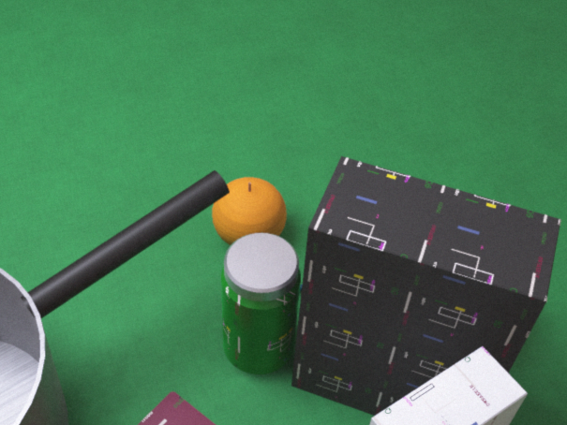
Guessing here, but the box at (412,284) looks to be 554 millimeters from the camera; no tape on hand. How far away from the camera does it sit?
488 millimeters.
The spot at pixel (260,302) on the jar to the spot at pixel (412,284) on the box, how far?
128 millimeters.
